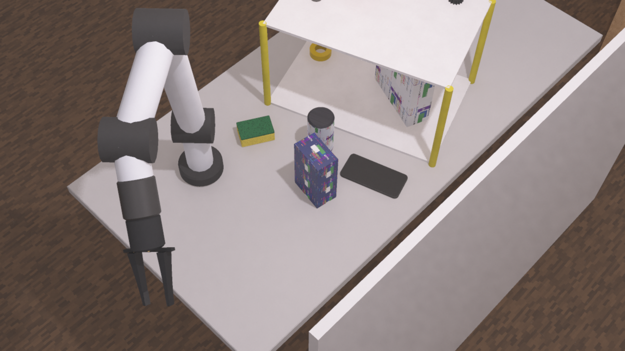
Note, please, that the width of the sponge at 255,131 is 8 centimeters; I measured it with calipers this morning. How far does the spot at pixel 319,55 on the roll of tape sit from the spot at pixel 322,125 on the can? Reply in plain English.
I get 30 centimeters.

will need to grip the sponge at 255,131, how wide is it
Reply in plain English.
8 centimeters

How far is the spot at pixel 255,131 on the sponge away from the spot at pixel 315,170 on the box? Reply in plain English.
25 centimeters

